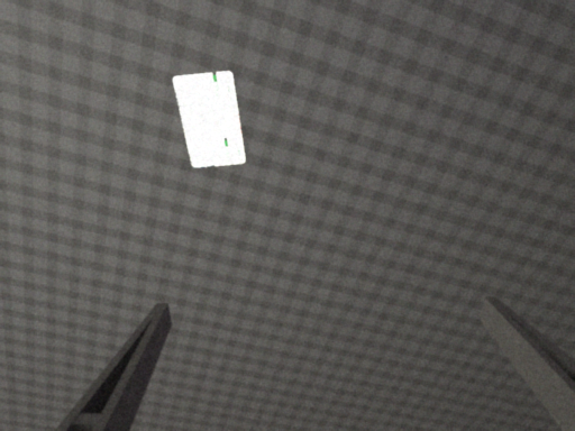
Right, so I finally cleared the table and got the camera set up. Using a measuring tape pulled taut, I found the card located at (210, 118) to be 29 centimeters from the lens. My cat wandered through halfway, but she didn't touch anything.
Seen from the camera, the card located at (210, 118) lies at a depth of 29 centimeters.
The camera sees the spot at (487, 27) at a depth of 26.5 centimeters.
